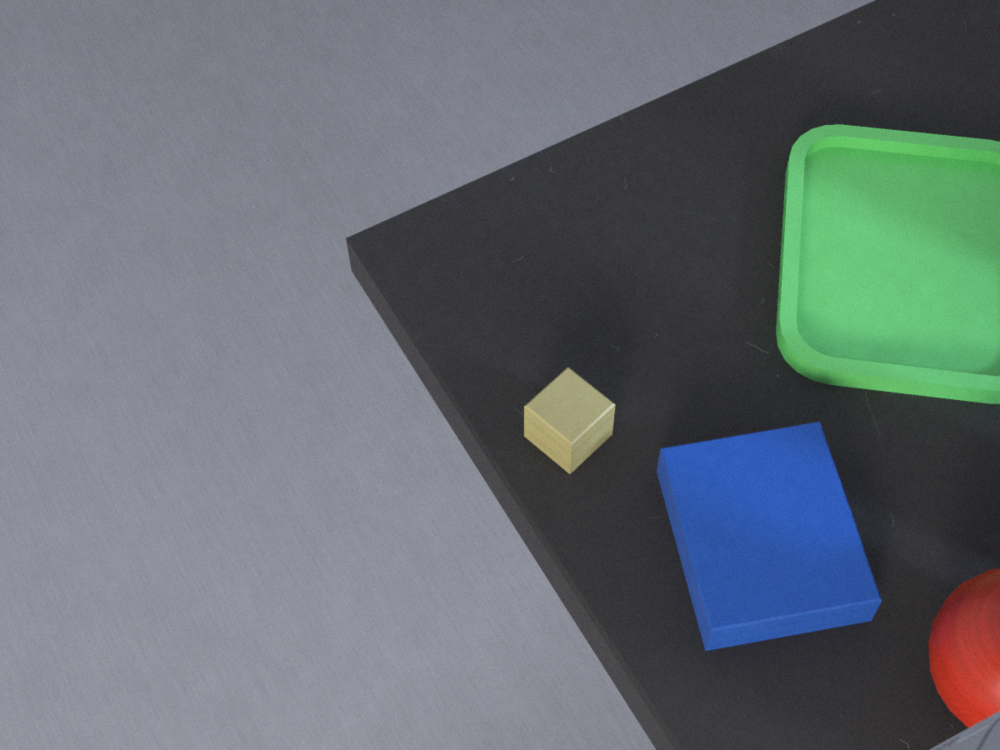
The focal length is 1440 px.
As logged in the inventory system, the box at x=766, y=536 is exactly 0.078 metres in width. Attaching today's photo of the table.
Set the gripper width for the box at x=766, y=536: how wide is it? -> 0.078 metres
